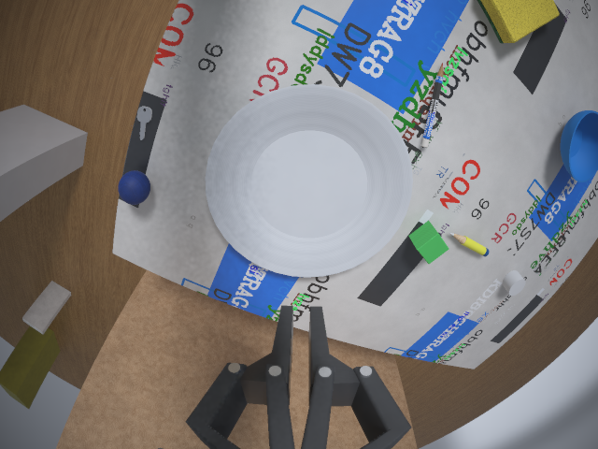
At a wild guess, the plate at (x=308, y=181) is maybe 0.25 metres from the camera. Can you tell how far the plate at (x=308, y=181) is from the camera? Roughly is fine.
around 0.33 metres

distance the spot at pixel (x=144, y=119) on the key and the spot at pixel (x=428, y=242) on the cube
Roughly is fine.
around 0.38 metres

